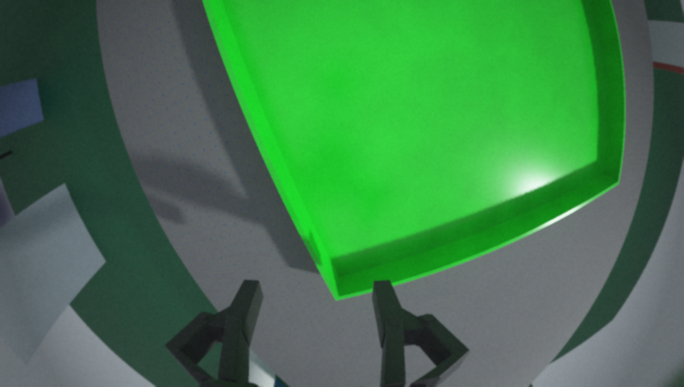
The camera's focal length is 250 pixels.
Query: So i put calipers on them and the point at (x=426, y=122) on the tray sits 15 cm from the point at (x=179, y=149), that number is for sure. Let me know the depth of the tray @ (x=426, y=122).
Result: Approximately 12.7 cm
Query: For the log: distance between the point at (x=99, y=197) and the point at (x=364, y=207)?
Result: Approximately 178.8 cm
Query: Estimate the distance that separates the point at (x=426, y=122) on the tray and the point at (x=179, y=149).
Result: 15 cm
